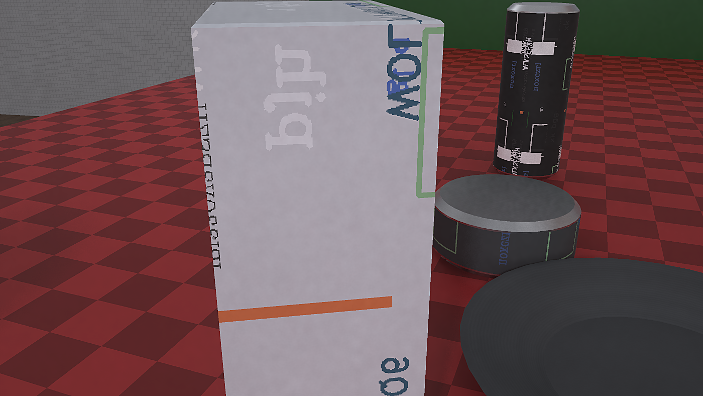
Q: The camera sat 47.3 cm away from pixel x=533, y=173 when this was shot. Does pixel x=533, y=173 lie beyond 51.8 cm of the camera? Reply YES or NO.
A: NO
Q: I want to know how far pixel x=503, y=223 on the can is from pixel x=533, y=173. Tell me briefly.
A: It comes to 17.2 cm.
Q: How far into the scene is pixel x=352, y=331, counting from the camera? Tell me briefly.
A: The camera is 17 cm from pixel x=352, y=331.
